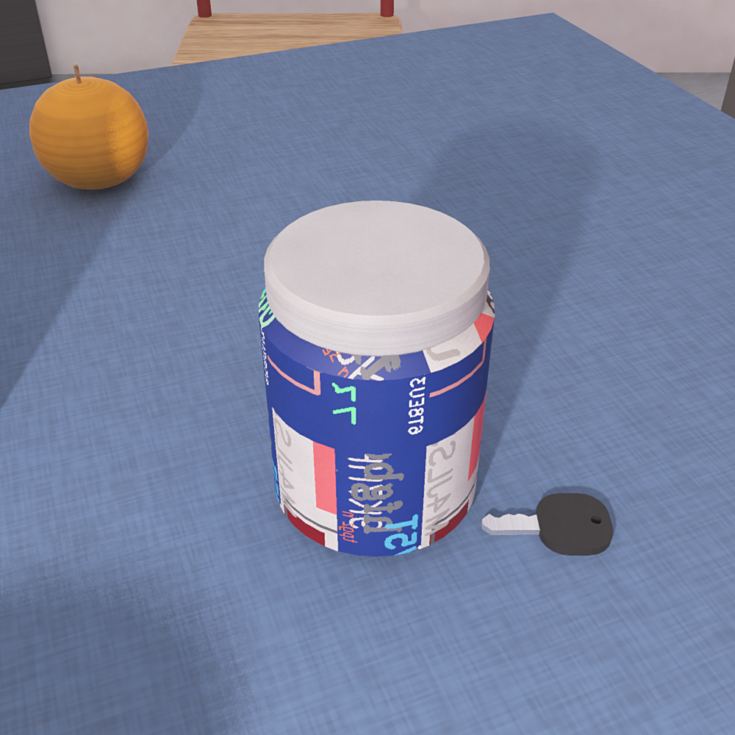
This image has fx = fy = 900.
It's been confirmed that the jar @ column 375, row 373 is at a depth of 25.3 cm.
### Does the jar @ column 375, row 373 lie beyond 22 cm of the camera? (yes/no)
Yes.

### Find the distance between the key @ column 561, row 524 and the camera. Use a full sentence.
The camera is separated from the key @ column 561, row 524 by 31.6 cm.

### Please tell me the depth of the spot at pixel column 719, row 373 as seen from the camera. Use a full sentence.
Measured from the camera, the spot at pixel column 719, row 373 is 38.6 cm away.

